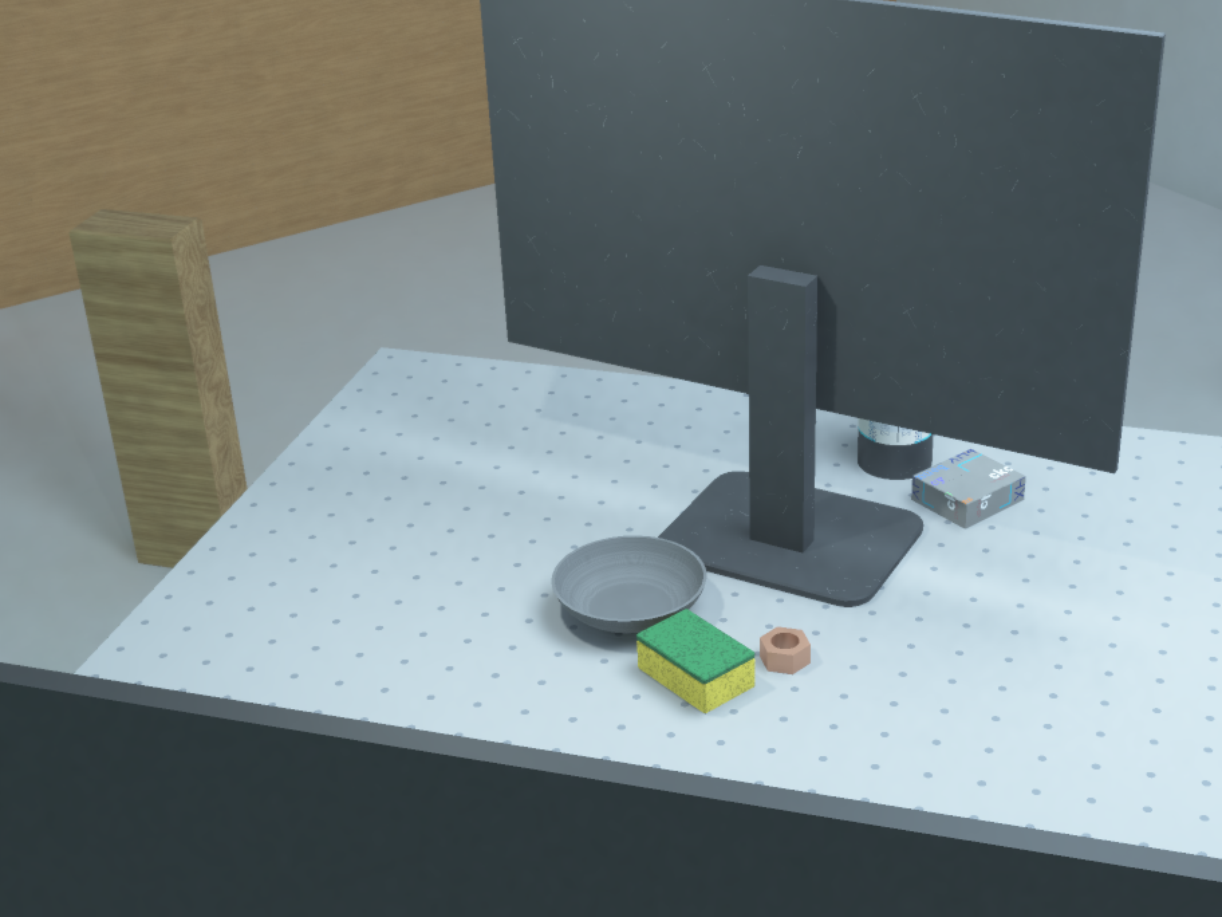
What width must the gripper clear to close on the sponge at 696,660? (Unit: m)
0.06
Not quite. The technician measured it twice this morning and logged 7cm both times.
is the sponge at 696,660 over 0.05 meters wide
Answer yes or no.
yes
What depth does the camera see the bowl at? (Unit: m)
1.81
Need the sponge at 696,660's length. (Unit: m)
0.11
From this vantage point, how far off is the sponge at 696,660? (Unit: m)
1.63
